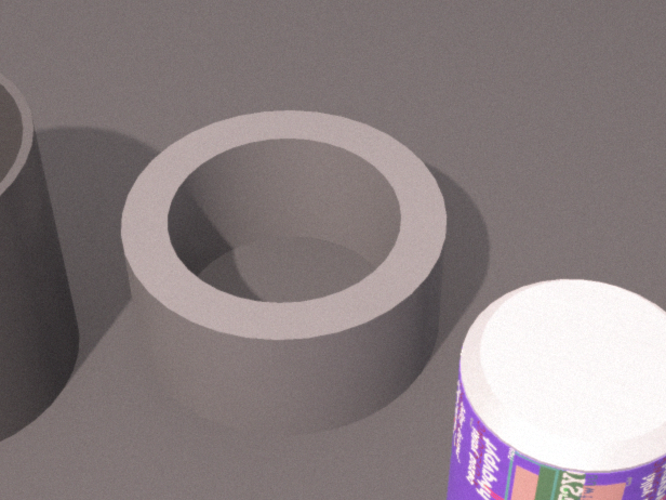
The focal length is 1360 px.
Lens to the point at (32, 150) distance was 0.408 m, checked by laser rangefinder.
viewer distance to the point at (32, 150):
0.408 m
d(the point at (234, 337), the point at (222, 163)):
0.084 m
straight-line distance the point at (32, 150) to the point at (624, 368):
0.199 m
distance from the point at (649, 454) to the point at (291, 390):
0.171 m
